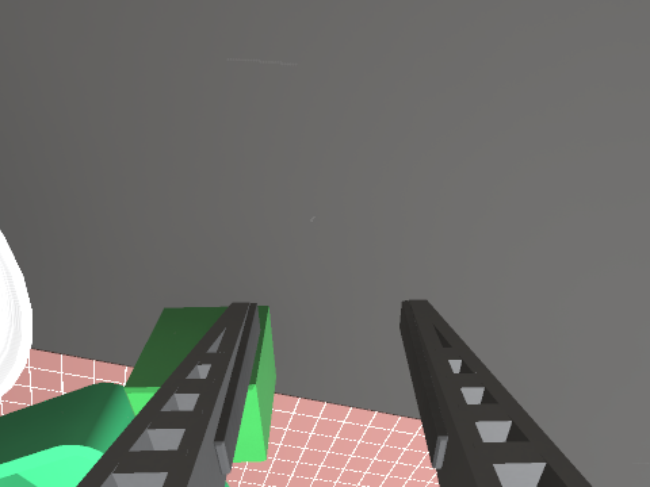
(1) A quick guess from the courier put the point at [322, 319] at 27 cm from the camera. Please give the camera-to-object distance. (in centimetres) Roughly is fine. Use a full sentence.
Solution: Along the camera's viewing axis, the point at [322, 319] is 16 cm out.
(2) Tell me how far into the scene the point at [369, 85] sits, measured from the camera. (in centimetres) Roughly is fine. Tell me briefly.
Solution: The depth at the point at [369, 85] is 12 cm.
